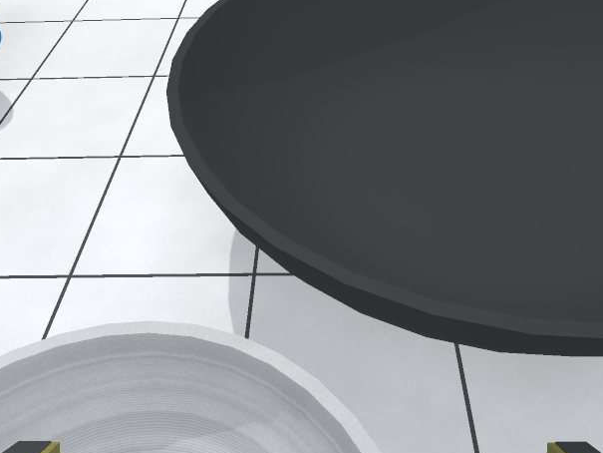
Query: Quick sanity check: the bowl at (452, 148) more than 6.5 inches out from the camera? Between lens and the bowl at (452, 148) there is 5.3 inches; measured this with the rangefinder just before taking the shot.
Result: No
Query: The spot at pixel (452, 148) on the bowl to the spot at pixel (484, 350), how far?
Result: About 2.3 inches
